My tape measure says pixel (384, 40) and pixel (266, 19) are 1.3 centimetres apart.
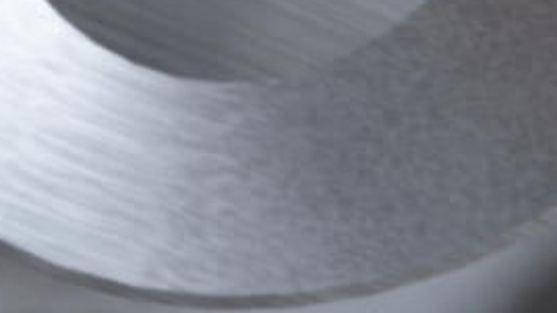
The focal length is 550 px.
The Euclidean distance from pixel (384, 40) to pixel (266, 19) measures 1.3 centimetres.
